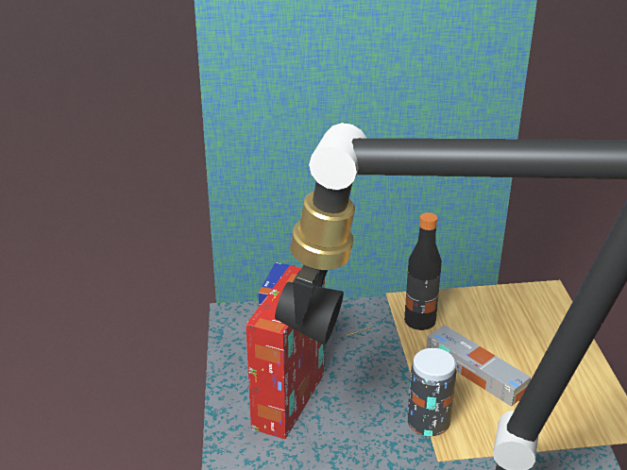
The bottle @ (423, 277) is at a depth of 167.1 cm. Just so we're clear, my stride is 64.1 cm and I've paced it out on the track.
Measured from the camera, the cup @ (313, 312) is 123.8 cm away.
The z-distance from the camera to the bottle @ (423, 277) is 167.1 cm.
